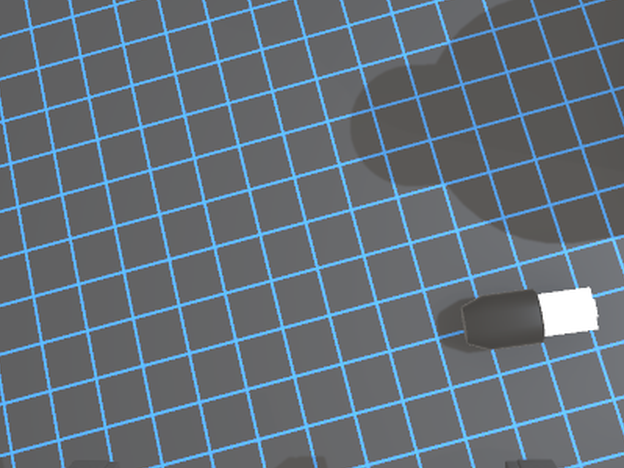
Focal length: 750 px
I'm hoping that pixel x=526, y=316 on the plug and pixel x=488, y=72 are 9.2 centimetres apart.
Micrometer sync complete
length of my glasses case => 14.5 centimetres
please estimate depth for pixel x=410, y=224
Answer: 22.5 centimetres
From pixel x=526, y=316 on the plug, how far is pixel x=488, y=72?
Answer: 7.6 centimetres
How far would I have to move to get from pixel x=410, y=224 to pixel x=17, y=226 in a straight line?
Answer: 12.2 centimetres
